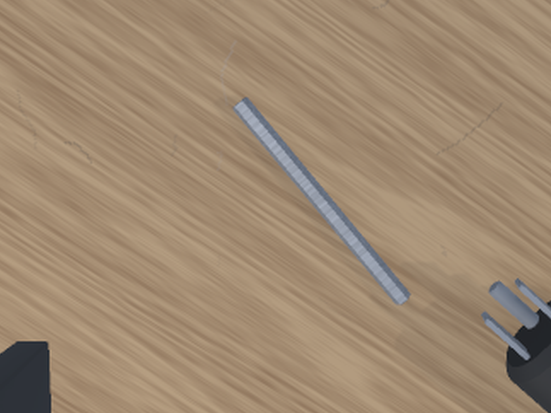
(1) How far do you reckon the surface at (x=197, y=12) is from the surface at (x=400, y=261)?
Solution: 9 cm
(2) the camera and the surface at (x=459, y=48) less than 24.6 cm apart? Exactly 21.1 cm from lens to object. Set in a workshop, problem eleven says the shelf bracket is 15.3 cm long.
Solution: Yes
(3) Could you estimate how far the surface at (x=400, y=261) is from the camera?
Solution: 22.6 cm
